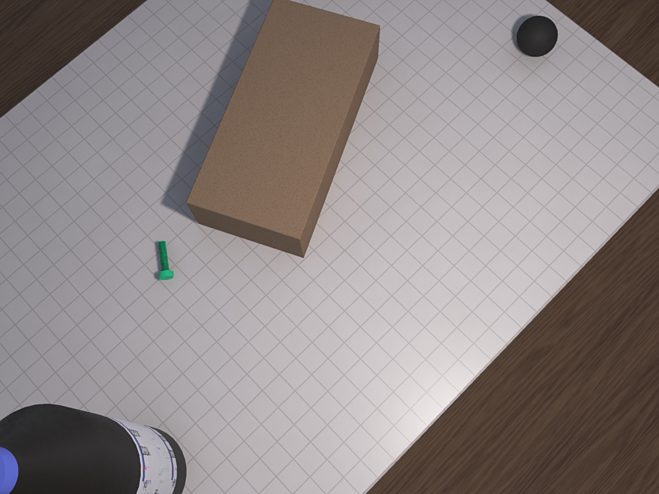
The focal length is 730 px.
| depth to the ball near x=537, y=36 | 76.2 cm |
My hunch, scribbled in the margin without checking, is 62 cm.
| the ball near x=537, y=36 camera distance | 76.2 cm |
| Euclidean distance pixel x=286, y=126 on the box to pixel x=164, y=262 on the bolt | 18.3 cm |
